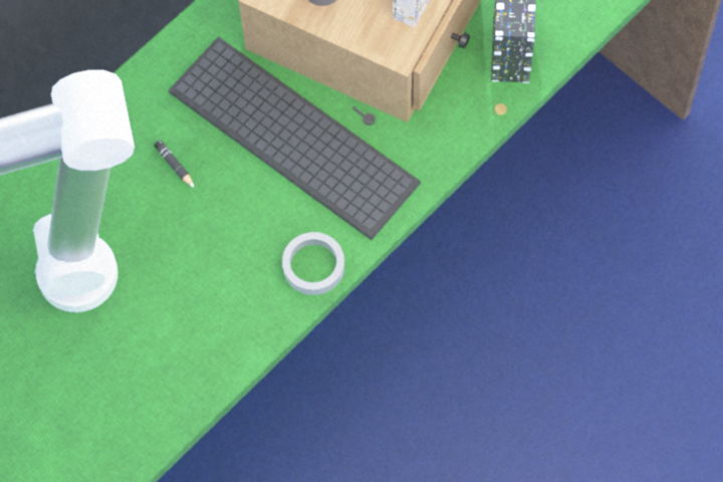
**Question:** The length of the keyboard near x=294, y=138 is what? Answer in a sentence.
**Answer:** Along its longest axis, the keyboard near x=294, y=138 measures 0.43 metres.

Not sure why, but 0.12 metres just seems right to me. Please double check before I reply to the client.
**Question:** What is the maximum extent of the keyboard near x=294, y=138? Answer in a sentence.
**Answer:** The overall length of the keyboard near x=294, y=138 works out to 0.43 metres.

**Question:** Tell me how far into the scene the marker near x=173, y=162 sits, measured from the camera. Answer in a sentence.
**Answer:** Relative to the camera, the marker near x=173, y=162 sits at a depth of 3.46 metres.

